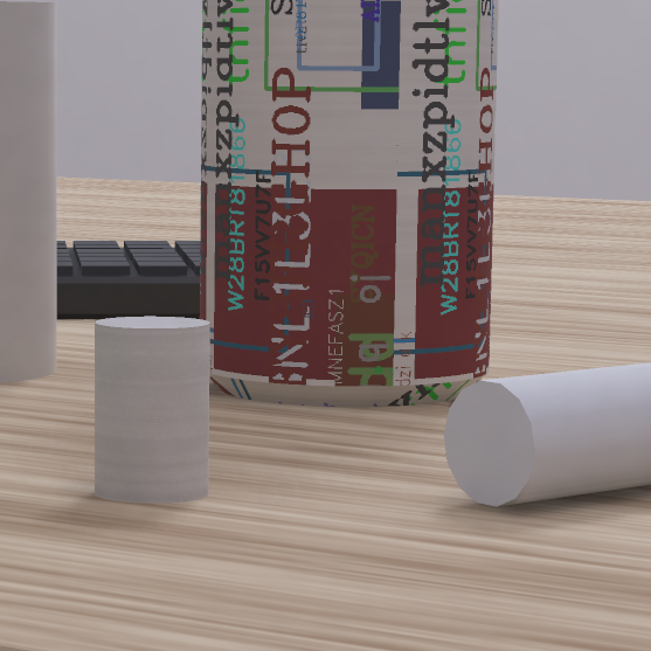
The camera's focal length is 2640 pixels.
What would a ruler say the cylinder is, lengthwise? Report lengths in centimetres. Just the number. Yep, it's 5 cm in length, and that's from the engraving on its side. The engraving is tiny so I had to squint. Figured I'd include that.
5
